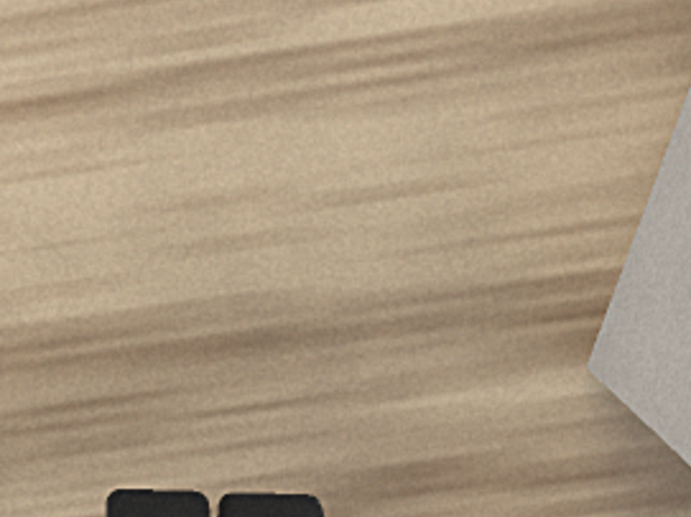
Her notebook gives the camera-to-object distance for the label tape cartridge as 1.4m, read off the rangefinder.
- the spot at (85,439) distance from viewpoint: 0.191m.
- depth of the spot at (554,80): 0.19m.
